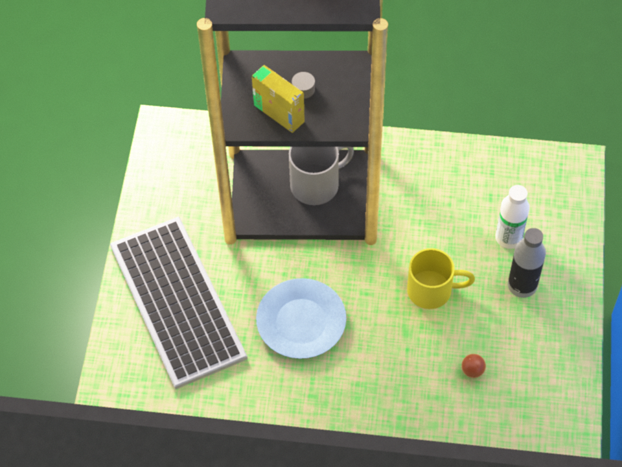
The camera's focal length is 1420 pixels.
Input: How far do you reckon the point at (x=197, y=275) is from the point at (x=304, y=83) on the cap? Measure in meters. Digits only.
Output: 0.4
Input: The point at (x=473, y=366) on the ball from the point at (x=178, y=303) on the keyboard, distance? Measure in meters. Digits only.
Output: 0.51
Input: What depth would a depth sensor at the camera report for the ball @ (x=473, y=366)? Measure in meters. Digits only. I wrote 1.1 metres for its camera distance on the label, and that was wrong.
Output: 2.31
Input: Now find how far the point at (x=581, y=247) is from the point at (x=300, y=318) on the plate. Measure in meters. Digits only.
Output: 0.5
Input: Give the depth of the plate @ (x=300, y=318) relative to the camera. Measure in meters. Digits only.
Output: 2.4
